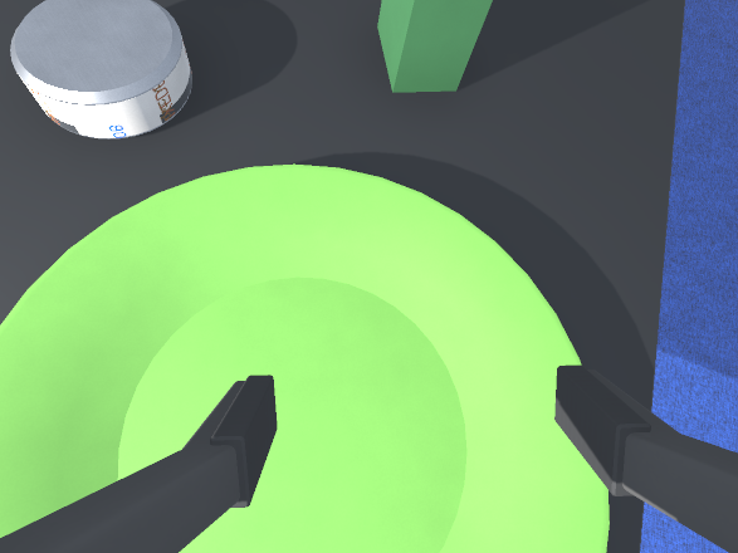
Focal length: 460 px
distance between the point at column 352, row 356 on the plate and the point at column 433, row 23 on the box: 19 centimeters.
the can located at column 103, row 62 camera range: 24 centimeters.
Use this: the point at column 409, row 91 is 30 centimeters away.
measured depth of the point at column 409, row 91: 30 centimeters.
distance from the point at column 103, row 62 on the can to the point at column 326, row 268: 16 centimeters.
